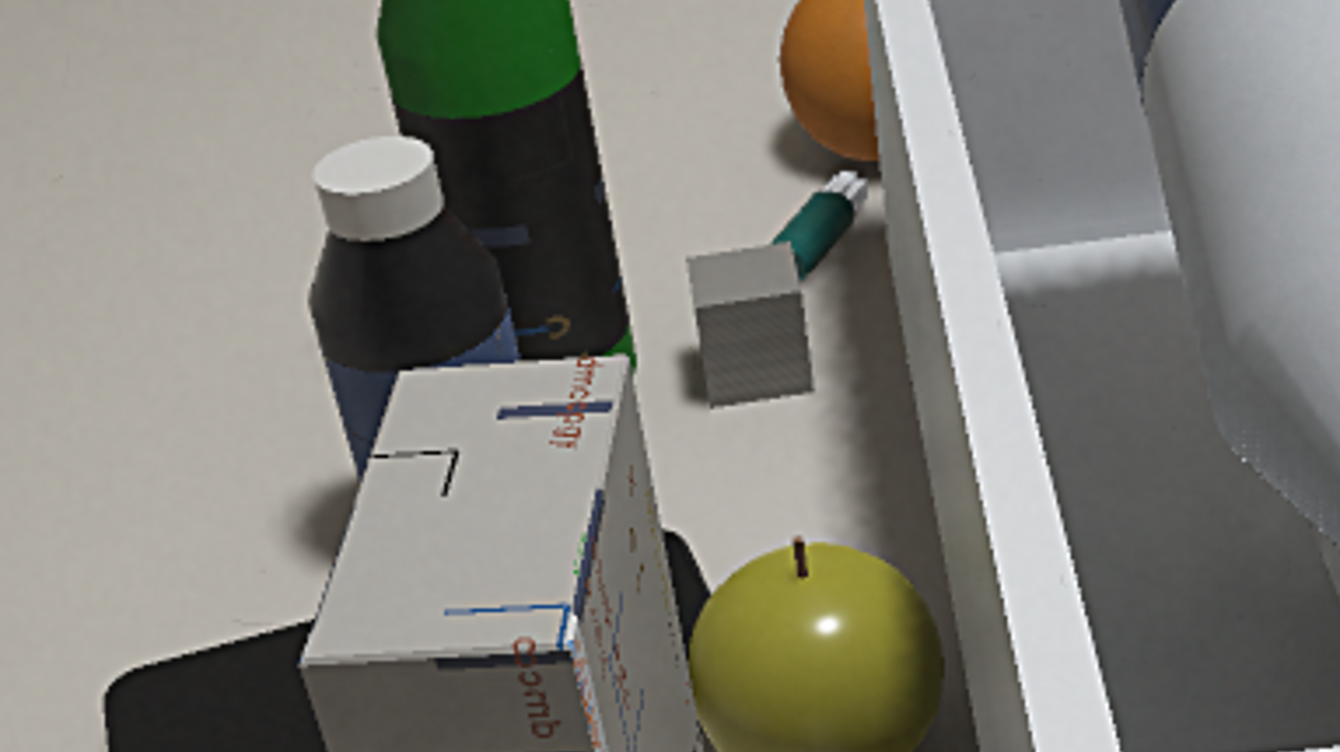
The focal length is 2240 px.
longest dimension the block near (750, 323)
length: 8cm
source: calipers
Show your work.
True size: about 8.0 cm (as stated)
There's nothing to calculate: the length is 8.0 cm.
